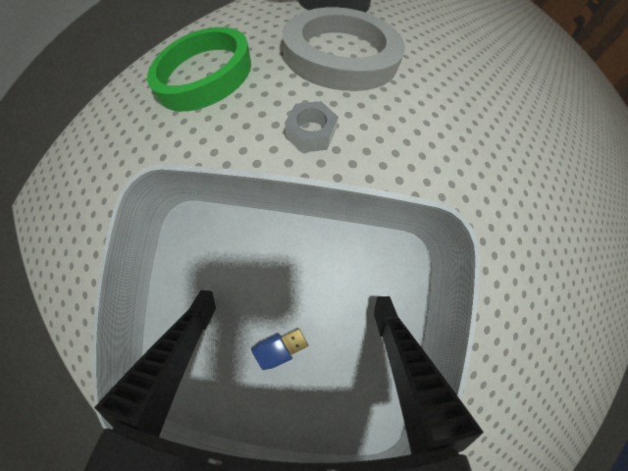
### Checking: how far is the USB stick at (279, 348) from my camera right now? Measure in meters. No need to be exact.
~0.14 m

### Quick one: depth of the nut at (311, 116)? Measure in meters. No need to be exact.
~0.17 m

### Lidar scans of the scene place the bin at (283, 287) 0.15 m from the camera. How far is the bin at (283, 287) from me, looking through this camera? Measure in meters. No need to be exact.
0.15 m

